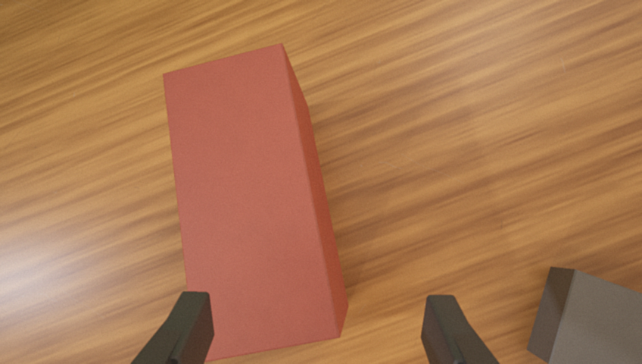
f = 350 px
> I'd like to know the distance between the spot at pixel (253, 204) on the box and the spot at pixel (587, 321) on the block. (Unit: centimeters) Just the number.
17.3
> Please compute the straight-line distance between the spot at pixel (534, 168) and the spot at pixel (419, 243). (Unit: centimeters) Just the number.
8.4
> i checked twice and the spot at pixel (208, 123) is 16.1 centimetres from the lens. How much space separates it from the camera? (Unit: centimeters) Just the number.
16.1
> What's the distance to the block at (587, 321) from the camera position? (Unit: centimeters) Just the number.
17.2
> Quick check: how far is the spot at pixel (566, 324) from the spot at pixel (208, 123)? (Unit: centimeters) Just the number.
20
